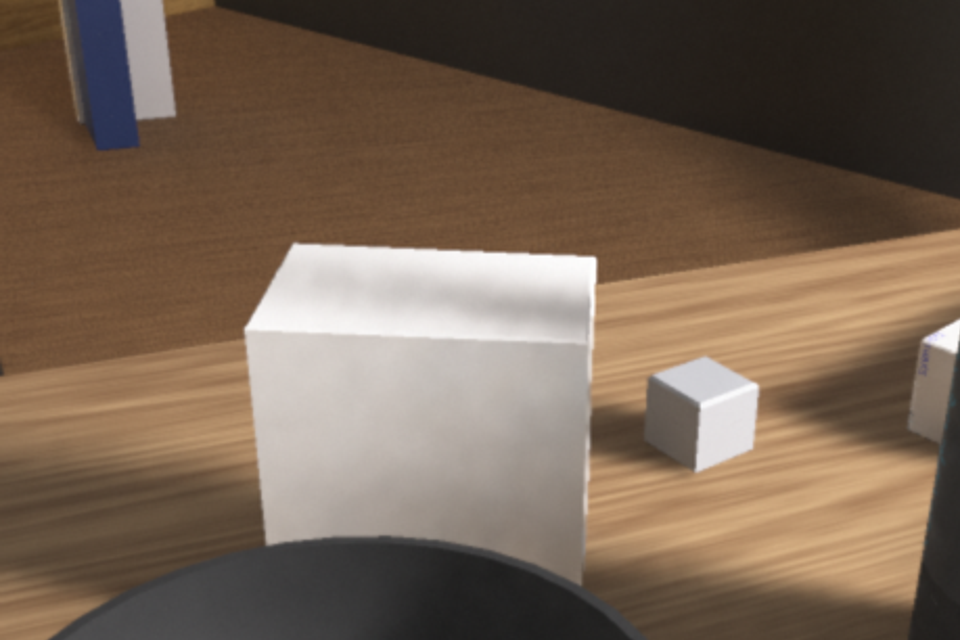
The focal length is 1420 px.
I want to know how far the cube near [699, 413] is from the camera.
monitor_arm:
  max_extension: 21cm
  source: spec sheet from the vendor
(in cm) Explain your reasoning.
Real size ≈ 3.7 cm
Endpoints: (647, 412), (754, 417)
Apparent size = √((754 − 647)² + (417 − 412)²) = 107 px
Depth = focal length × real size ÷ apparent size = 1420 × 3.7 ÷ 107 = 49.1 cm
